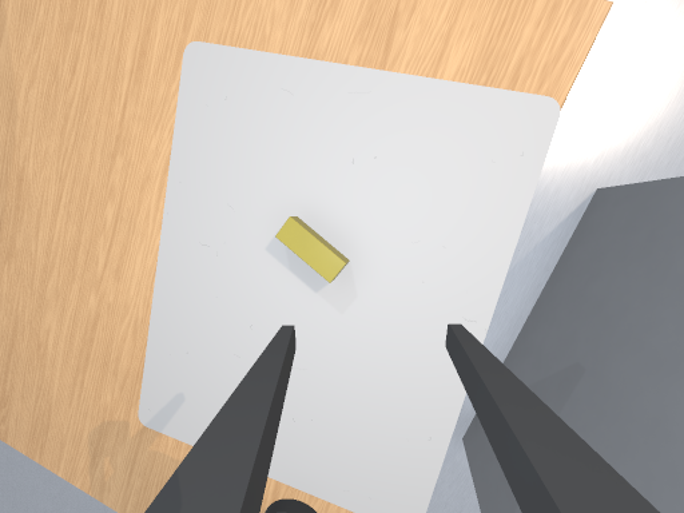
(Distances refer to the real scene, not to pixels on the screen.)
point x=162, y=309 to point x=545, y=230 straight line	91.9 centimetres
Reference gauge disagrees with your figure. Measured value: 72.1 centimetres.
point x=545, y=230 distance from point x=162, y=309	72.1 centimetres
